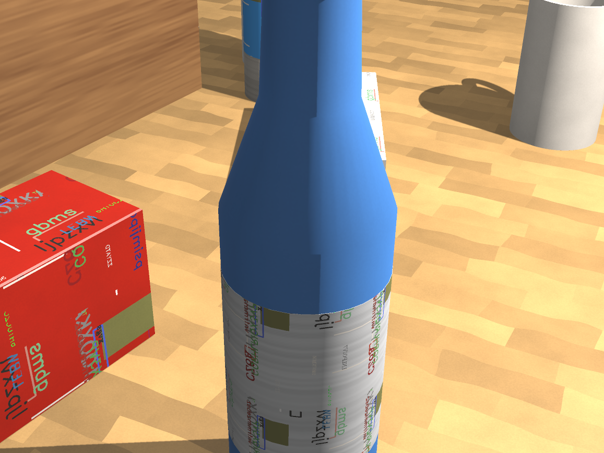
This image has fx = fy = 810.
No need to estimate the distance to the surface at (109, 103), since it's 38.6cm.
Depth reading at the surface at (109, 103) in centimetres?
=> 38.6
